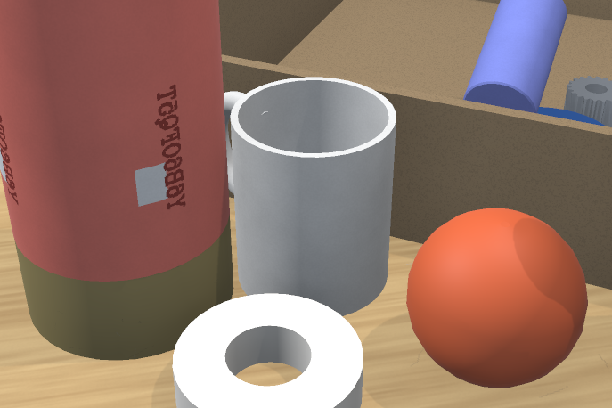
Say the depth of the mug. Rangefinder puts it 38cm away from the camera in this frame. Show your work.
Distance from the camera = 38.0 cm (from the question)
Answer: 38.0 cm
